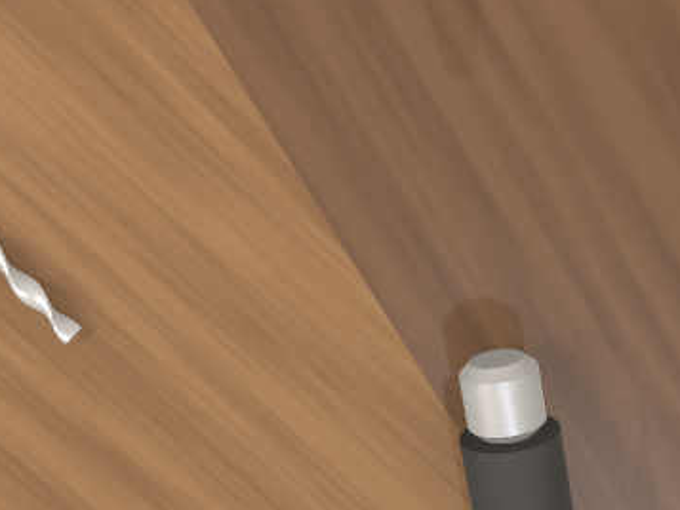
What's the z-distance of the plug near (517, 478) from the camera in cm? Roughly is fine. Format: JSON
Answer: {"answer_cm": 20}
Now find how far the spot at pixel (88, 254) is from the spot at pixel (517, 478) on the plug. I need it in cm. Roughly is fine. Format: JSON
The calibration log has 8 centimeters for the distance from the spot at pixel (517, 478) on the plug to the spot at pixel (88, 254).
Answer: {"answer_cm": 8}
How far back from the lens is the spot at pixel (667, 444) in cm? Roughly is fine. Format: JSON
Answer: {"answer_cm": 20}
